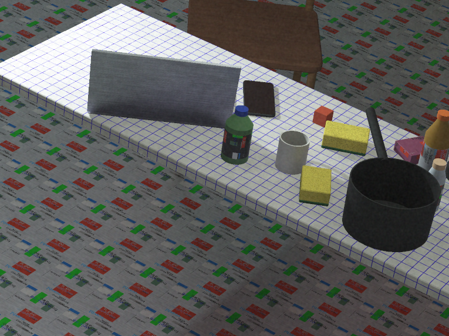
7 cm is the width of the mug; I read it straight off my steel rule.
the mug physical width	7 cm
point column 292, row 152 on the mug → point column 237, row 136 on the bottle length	13 cm
